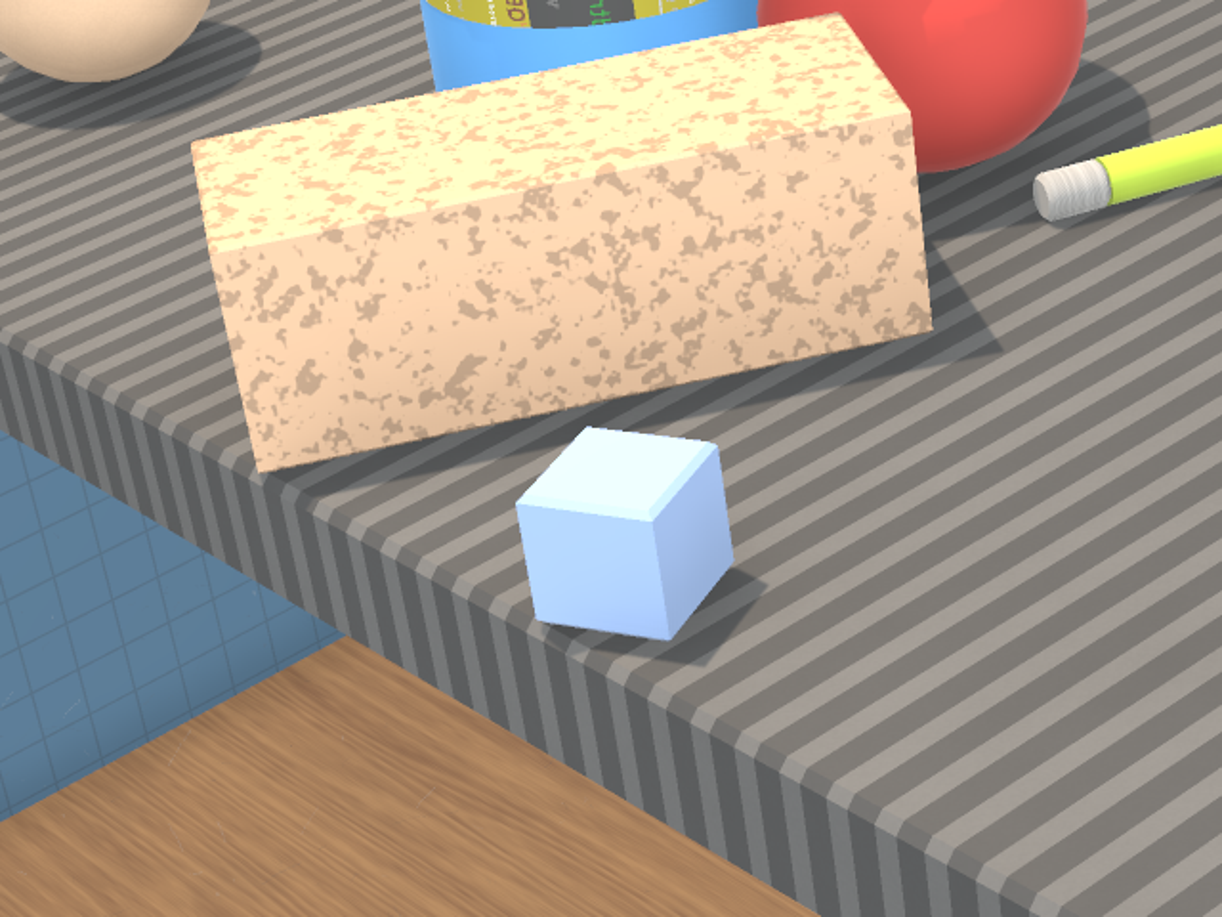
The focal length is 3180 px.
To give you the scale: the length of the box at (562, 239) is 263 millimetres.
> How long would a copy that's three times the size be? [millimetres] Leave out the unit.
789
